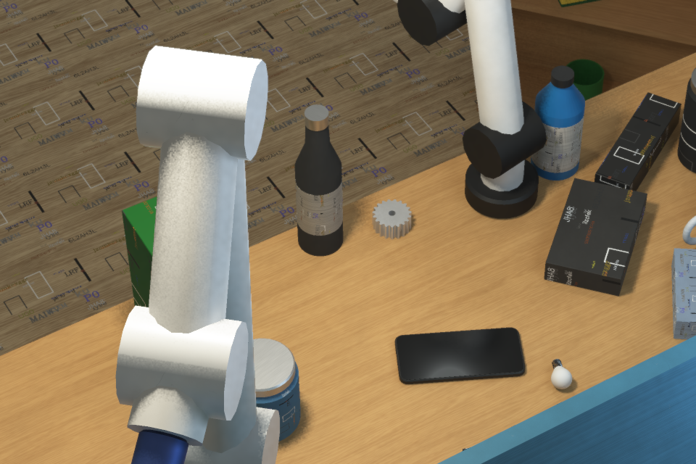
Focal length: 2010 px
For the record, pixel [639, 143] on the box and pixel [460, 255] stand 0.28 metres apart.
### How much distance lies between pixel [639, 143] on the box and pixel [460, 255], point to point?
0.28 metres

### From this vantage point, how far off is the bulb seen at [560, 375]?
2.28 metres

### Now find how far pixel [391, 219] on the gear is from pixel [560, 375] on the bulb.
0.31 metres

